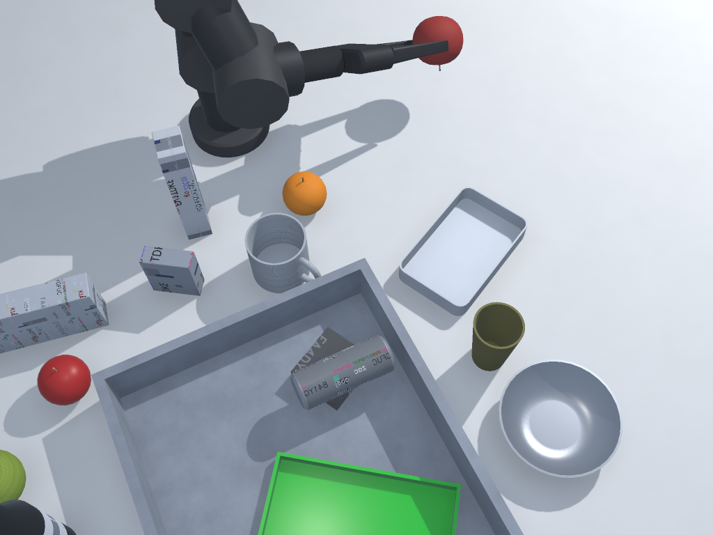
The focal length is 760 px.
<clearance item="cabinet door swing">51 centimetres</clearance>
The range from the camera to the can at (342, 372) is 99 centimetres.
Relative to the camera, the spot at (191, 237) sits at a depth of 118 centimetres.
